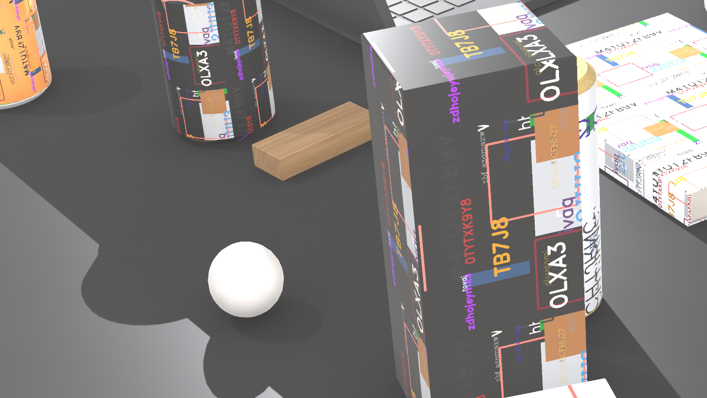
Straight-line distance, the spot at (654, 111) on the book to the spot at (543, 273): 28.9 cm.
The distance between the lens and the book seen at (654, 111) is 95.8 cm.
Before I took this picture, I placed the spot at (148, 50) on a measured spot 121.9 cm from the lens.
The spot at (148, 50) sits 121.9 cm from the camera.
